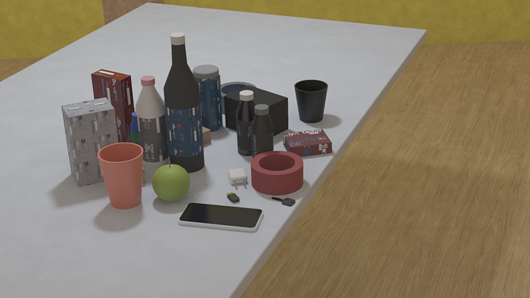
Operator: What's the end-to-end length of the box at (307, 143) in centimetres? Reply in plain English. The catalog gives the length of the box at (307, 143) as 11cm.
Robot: No need to estimate: it's 11cm.
